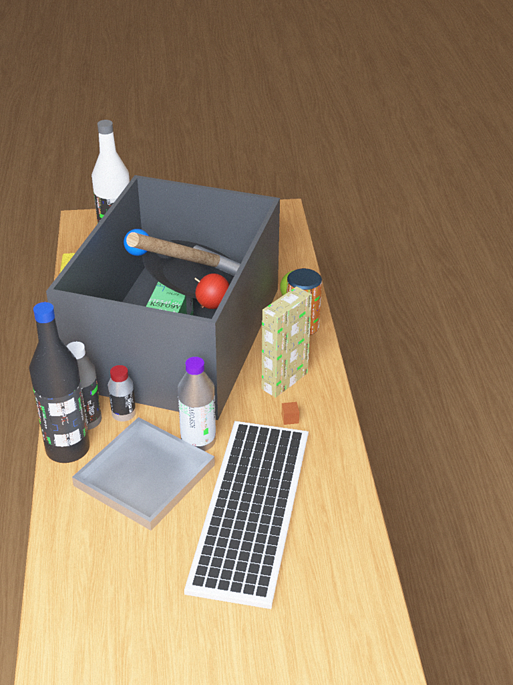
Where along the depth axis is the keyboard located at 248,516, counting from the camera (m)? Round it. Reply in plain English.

It's roughly 1.5 m from the lens.

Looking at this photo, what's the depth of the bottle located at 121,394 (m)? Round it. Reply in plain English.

I'd estimate 1.7 m.

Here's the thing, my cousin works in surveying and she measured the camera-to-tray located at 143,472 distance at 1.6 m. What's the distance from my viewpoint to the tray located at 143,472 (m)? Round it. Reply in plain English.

That's given as 1.6 m.

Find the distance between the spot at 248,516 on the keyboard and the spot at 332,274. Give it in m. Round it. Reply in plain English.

I get 1.8 m.

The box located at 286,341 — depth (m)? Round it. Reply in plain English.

1.7 m.

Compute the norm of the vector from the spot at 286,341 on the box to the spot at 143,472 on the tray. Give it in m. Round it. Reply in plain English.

Straight line: 0.3 m.

